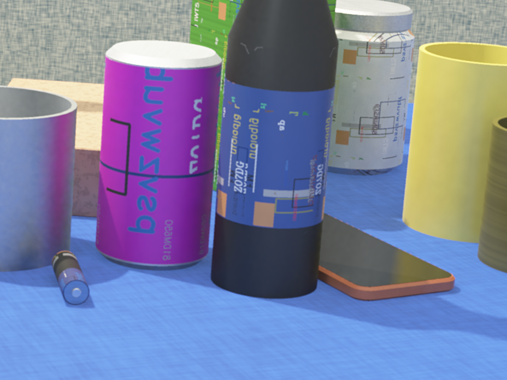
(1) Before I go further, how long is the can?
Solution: Around 0.132 metres, longest side.
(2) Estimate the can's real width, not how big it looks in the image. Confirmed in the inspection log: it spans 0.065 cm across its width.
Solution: Roughly 0.065 metres. The 0.065 cm figure must have the wrong number or unit.
